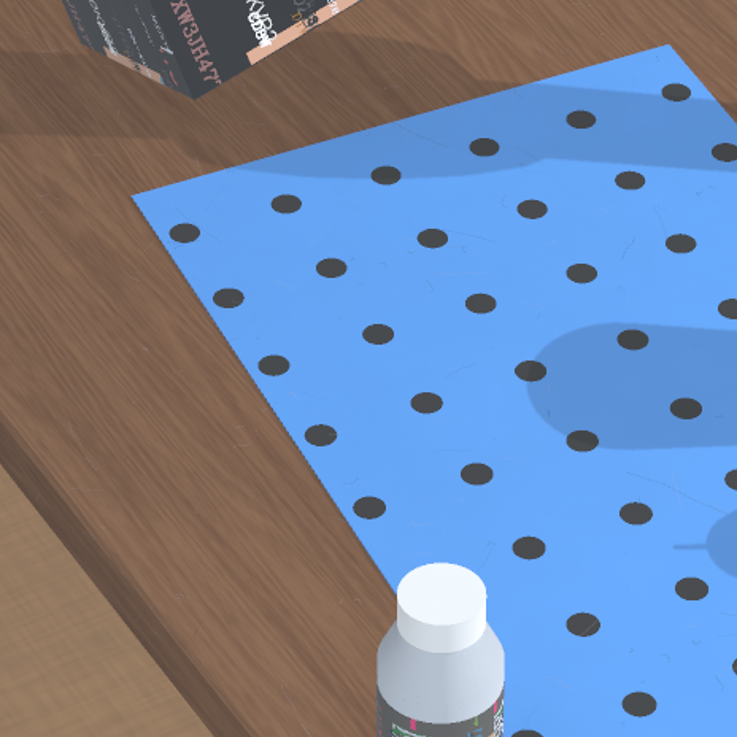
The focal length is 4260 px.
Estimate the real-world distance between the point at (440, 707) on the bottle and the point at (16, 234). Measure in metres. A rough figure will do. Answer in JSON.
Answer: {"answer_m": 0.4}
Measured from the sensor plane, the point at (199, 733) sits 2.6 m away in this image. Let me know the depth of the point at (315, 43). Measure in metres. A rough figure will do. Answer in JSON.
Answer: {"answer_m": 1.8}
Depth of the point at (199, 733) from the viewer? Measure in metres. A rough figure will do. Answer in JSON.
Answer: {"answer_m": 2.6}
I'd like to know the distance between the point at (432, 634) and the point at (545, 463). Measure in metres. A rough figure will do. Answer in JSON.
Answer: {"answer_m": 0.2}
